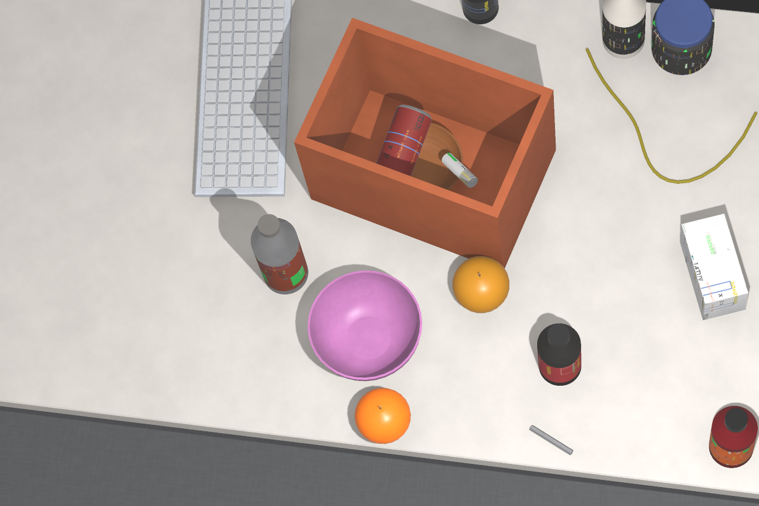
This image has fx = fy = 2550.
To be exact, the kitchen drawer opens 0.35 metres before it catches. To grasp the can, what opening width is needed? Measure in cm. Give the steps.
Depth ≈ 360.1 cm
Opposite edges: (388, 132), (422, 145)
Apparent span = √((422 - 388)² + (145 - 132)²) = 36 px
Real span = depth · apparent span / focal length = 360.1 · 36 / 2550 = 5.1 cm
